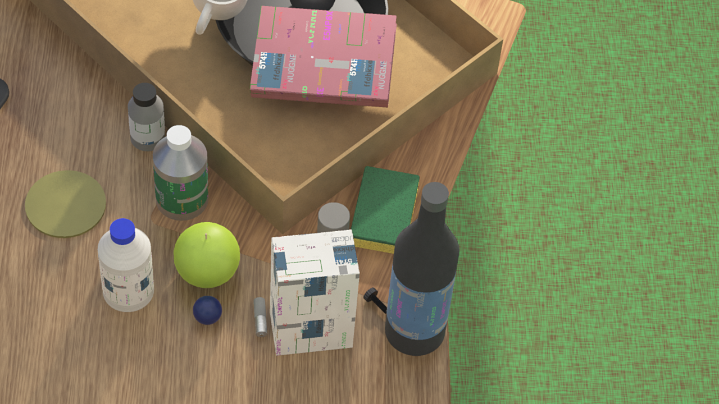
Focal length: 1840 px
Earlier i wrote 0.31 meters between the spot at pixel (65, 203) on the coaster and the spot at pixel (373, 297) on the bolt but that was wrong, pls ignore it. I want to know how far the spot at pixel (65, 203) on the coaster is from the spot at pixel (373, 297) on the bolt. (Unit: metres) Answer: 0.42 meters
